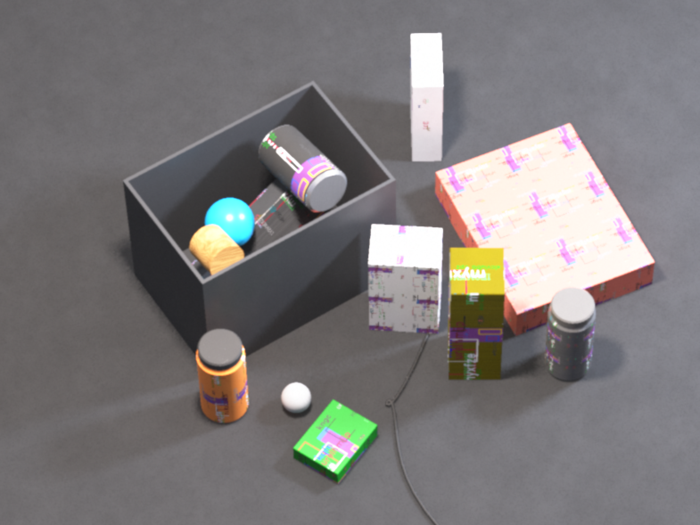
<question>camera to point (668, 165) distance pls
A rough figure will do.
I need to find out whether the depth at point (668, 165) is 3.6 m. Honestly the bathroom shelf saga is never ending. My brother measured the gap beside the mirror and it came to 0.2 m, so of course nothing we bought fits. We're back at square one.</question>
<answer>The camera is 4.4 m from point (668, 165).</answer>
